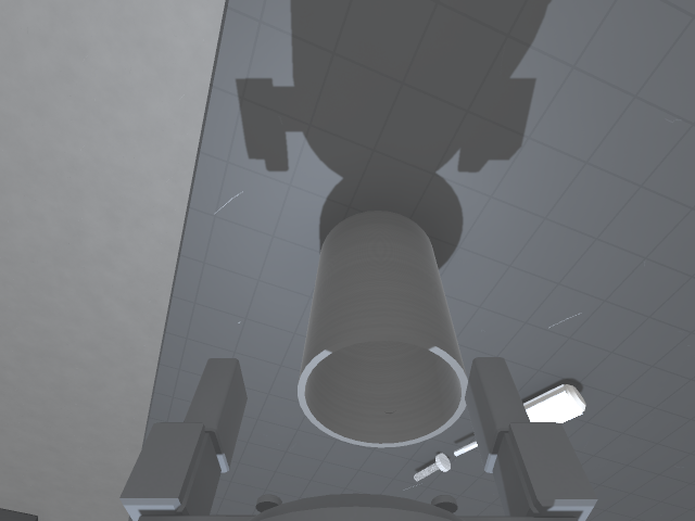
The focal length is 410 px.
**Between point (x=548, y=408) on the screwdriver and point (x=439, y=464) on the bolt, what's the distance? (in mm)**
~109 mm.

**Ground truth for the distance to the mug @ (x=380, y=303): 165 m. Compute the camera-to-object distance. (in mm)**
About 165 mm, going by the photo. Is 165 m a typo?

